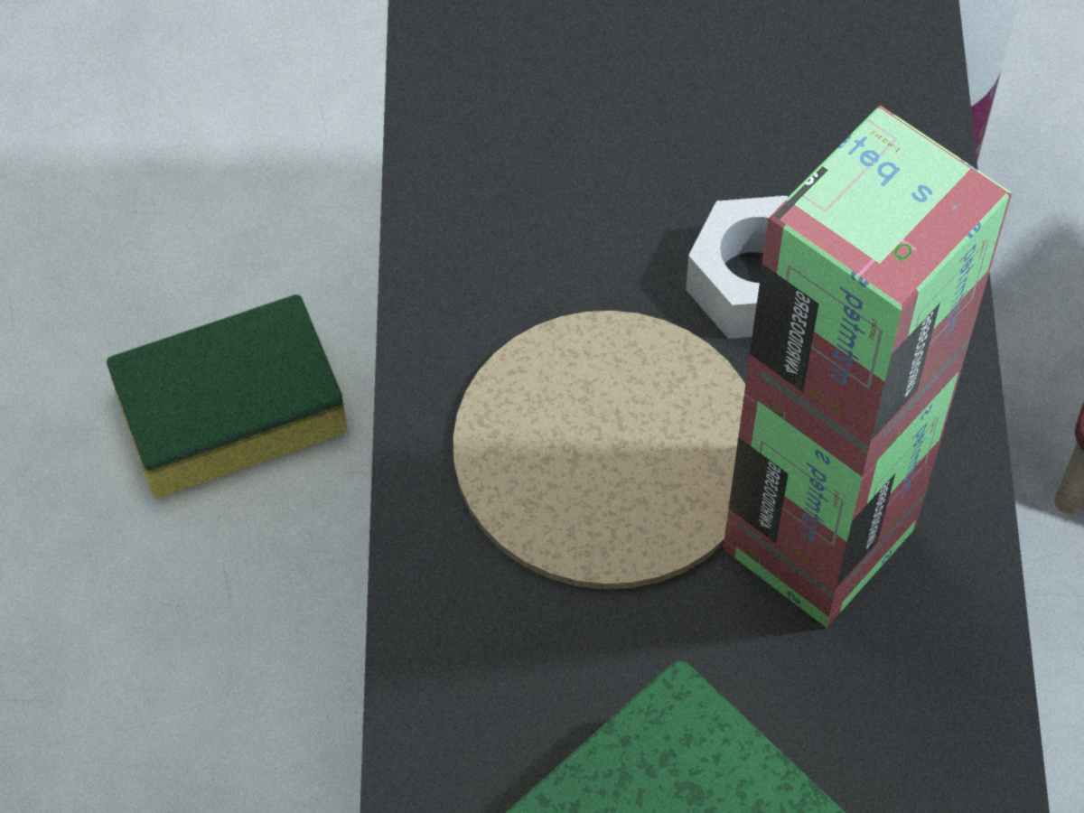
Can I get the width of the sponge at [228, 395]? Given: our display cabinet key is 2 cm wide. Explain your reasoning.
Depth ~ 103.3 cm
Edge pixels: (129, 429), (327, 360)
Apparent span = sqrt((327 - 129)**2 + (429 - 360)**2) = 210 px
Focal length ~ 2440 px
Physical span = depth * apparent span / focal length = 103.3 * 210 / 2440 = 8.9 cm
